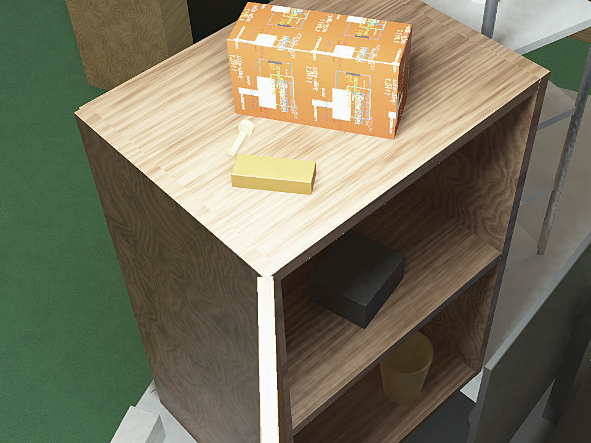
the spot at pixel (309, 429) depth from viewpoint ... 1318 millimetres.
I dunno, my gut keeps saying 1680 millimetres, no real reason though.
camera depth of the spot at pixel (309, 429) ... 1318 millimetres.
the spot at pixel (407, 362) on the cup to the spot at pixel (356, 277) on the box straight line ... 333 millimetres.
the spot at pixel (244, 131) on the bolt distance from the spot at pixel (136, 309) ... 395 millimetres.
